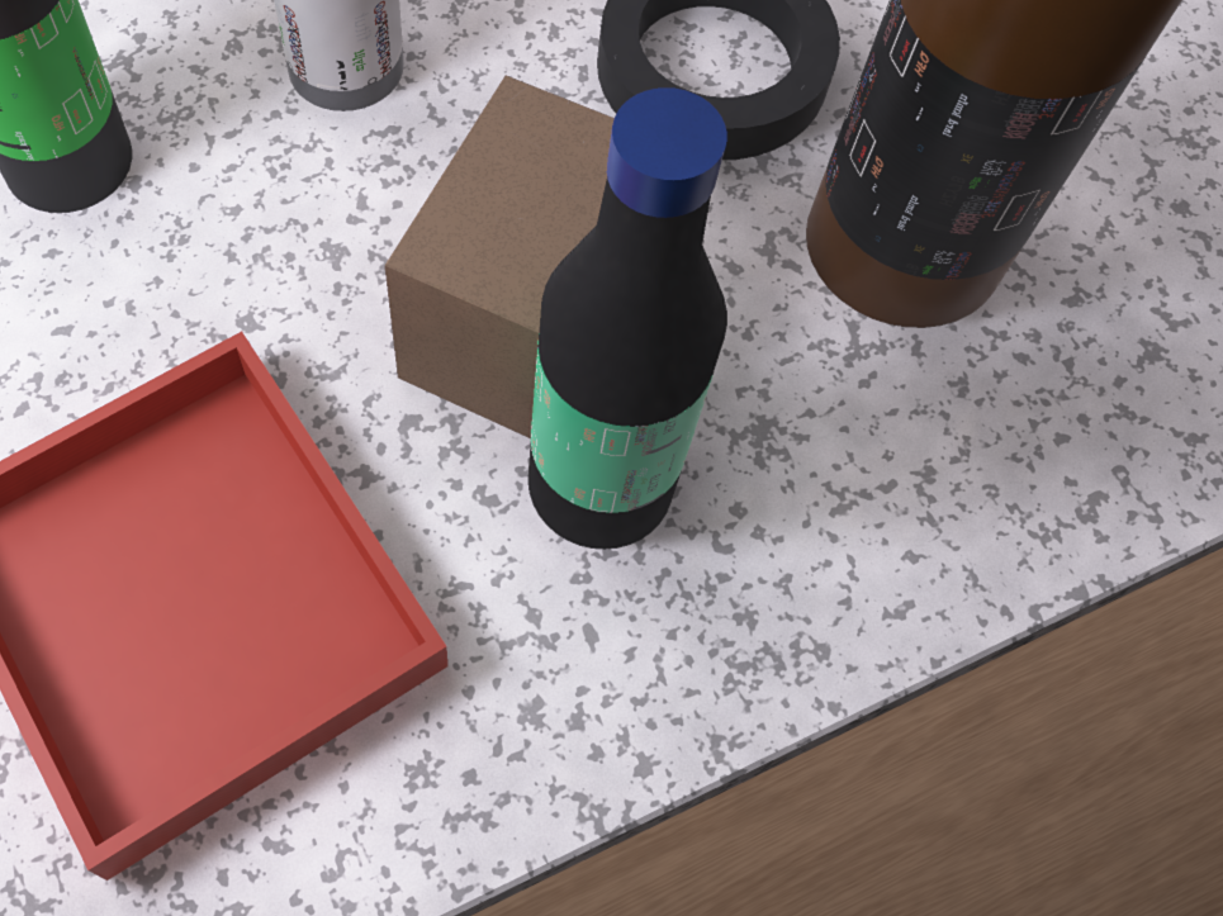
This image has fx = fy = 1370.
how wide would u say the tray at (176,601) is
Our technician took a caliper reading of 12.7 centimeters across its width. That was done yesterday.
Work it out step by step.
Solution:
Real size = 12.7 cm (as stated)
So the width is 12.7 cm.
